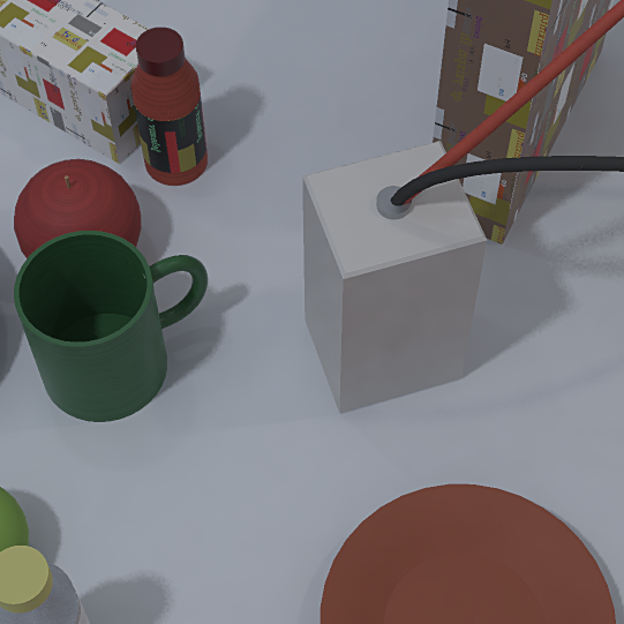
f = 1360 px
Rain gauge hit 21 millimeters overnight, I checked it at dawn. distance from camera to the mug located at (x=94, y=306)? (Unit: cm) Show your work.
True size ≈ 10.1 cm
Opposite edges: (15, 281), (165, 352)
Size in the image = √((165 − 15)² + (352 − 281)²) = 166 px
Distance from the camera = focal length × true size / size in the image = 1360 × 10.1 / 166 = 82.7 cm
